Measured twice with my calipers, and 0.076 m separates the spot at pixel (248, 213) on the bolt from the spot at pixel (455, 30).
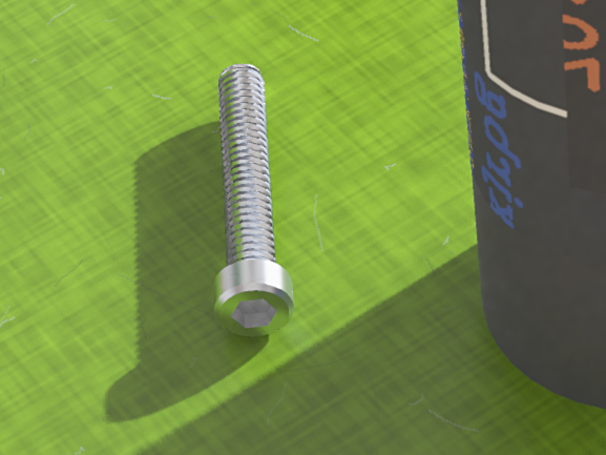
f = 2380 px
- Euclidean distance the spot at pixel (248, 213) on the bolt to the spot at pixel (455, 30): 0.076 m
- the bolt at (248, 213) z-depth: 0.469 m
